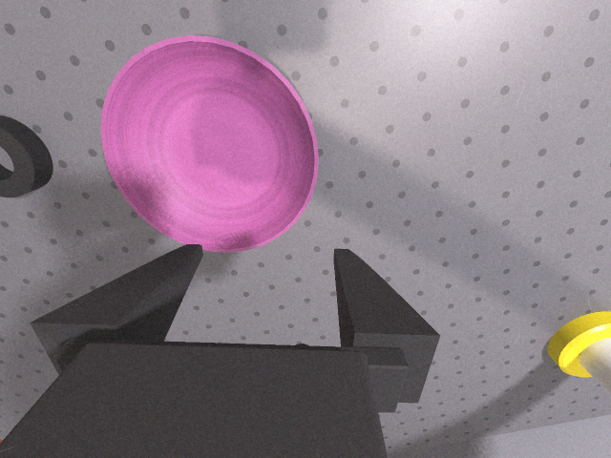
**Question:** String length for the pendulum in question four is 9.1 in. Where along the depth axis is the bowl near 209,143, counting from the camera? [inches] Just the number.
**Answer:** 9.1

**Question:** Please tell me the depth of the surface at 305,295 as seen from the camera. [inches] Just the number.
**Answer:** 12.2

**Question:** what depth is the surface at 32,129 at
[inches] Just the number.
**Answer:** 9

